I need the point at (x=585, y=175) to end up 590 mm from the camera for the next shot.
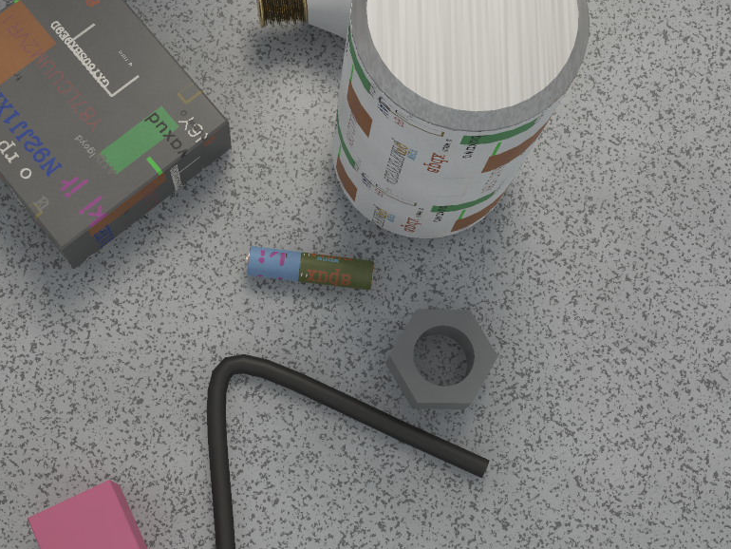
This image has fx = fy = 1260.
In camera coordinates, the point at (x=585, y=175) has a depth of 465 mm.
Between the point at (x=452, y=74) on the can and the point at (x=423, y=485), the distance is 159 mm.
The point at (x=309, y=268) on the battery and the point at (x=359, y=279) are 18 mm apart.
